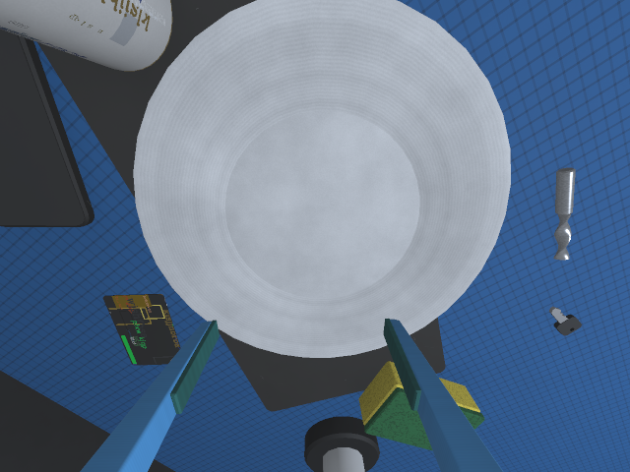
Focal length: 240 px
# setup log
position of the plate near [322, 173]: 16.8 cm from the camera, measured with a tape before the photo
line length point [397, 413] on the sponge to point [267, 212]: 21.9 cm
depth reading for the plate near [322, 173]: 16.8 cm
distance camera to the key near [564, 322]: 22.5 cm
